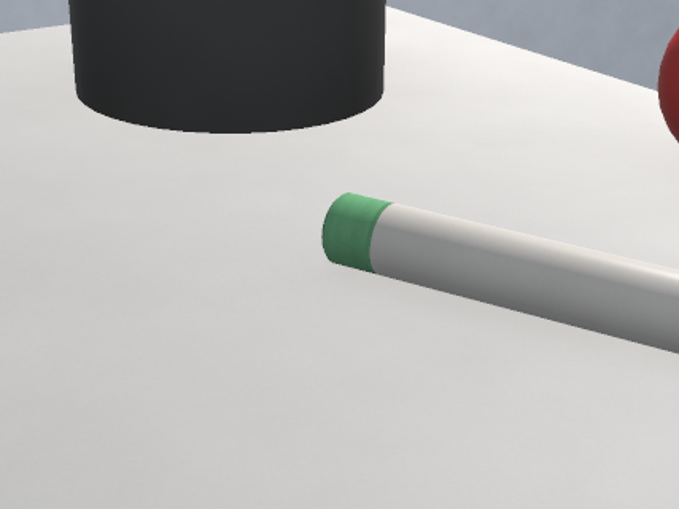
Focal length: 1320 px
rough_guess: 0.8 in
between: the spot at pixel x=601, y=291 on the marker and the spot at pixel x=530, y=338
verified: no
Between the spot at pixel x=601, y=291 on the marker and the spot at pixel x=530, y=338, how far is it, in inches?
0.6
